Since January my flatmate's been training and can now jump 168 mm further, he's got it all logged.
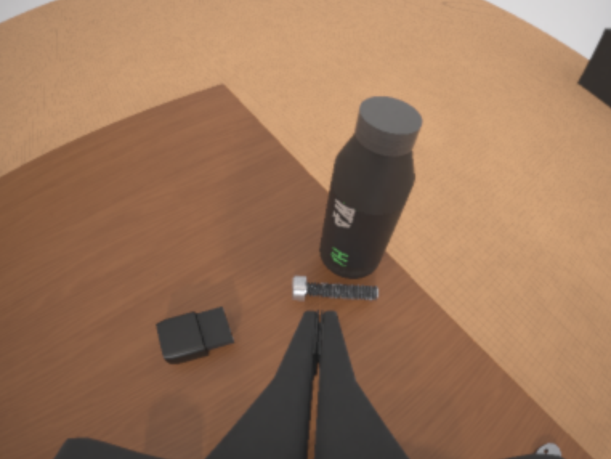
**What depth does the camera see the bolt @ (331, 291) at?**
211 mm

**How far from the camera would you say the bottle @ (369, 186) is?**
163 mm

